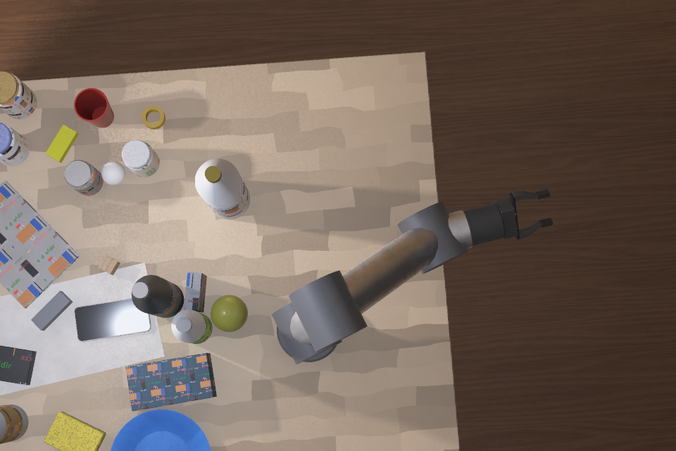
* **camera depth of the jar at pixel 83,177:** 2.21 m
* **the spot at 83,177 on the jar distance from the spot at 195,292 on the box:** 0.33 m
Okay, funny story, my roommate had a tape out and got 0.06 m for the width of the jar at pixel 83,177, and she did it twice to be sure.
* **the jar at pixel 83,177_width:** 0.06 m
